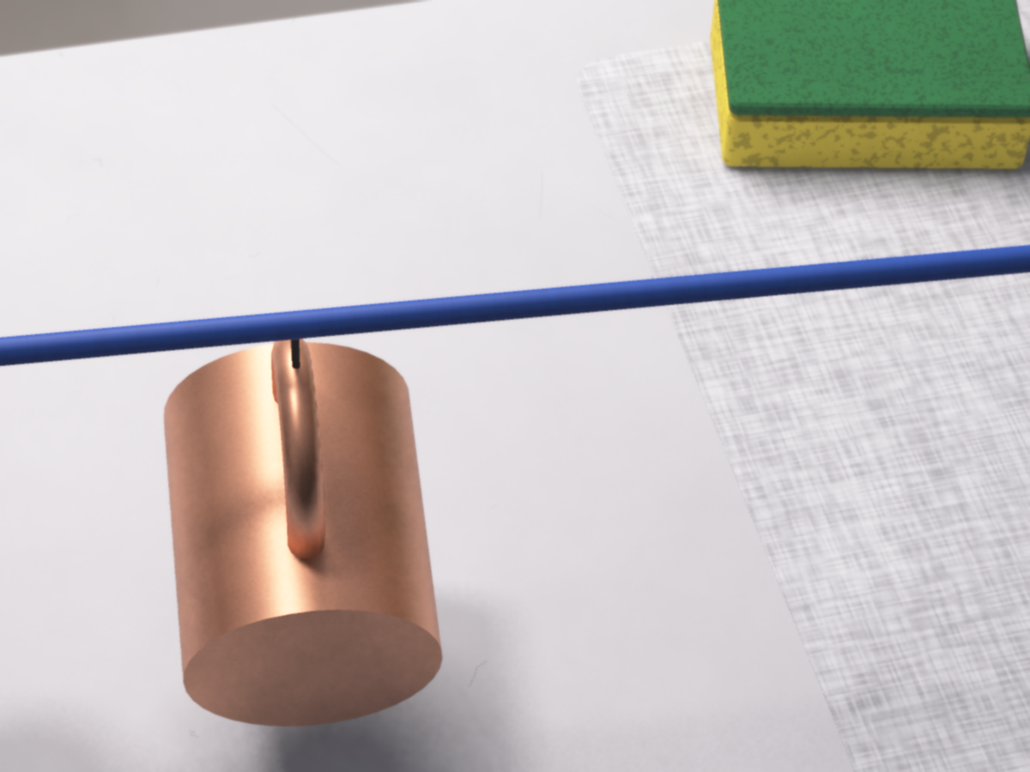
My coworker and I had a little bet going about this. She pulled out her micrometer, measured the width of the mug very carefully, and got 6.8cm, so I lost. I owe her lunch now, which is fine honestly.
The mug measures 6.8cm across.
